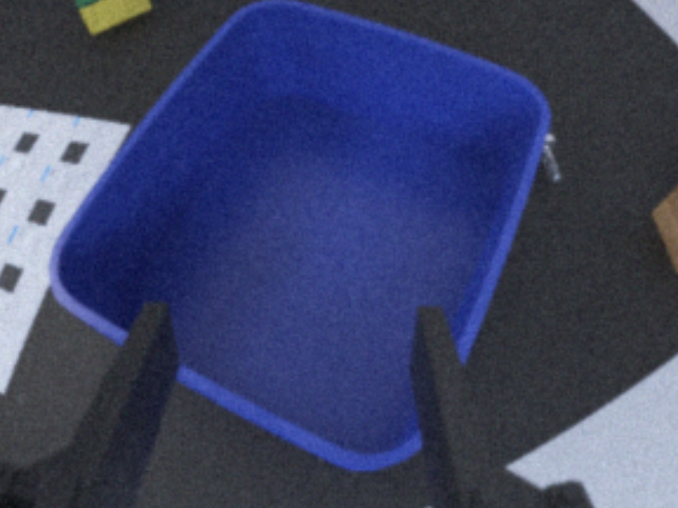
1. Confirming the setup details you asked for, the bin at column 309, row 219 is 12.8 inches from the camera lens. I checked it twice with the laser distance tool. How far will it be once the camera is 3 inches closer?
9.8 inches
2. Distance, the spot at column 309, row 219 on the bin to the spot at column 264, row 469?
6 inches
